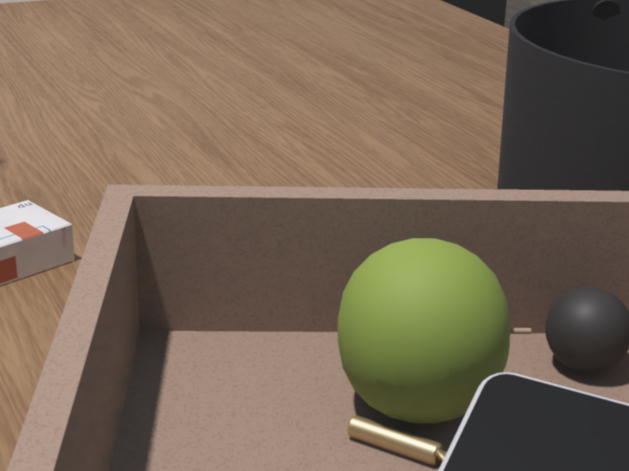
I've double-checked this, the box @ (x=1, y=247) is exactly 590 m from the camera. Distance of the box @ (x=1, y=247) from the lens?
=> I think there's been a mix-up: it looks like 593 mm, not 590 m.
